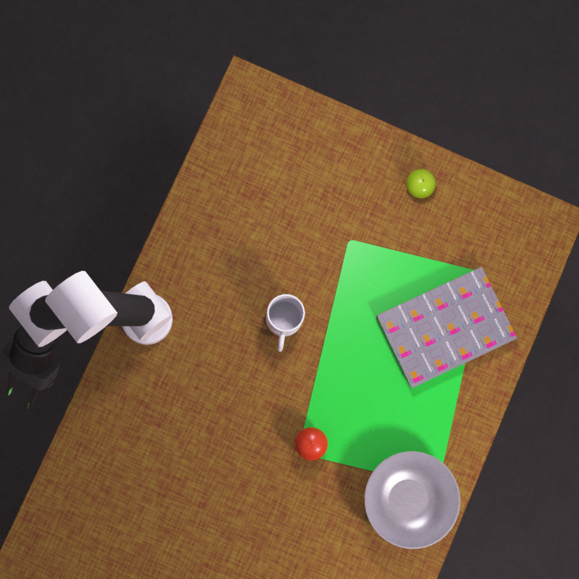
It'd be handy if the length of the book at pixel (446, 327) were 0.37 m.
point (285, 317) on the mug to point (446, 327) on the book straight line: 0.33 m
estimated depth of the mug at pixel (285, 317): 2.53 m
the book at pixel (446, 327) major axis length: 0.24 m
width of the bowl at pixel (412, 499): 0.19 m
